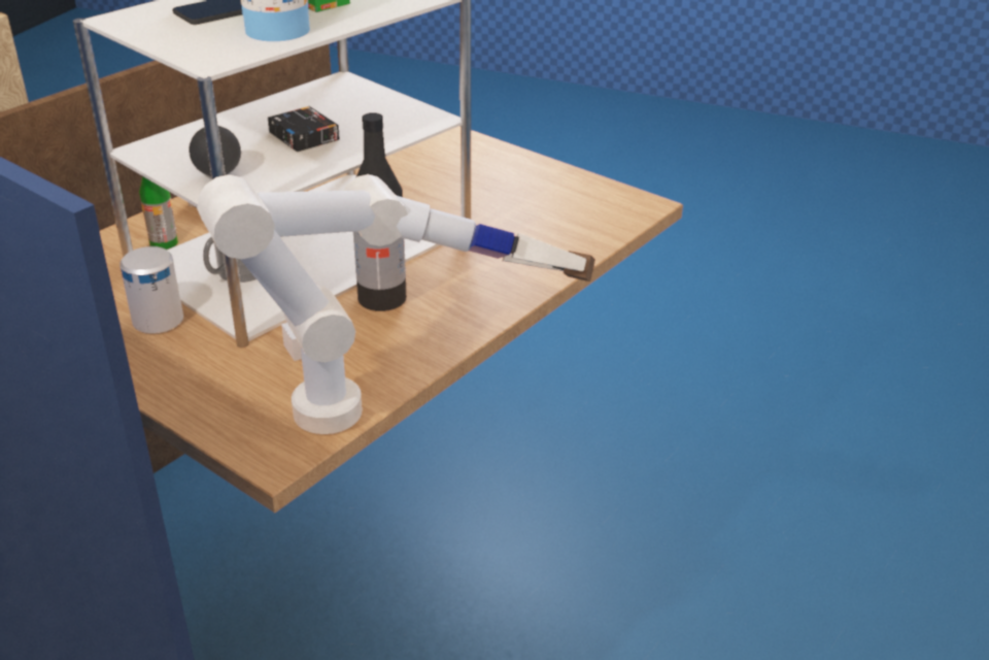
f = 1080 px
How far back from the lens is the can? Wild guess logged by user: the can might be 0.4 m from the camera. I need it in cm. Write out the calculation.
Actual size ≈ 12.4 cm
Edge pixels: (143, 248), (160, 332)
Apparent size = √((160 − 143)² + (332 − 248)²) = 86 px
Depth = focal length × actual size ÷ apparent size = 1080 × 12.4 ÷ 86 = 155.7 cm
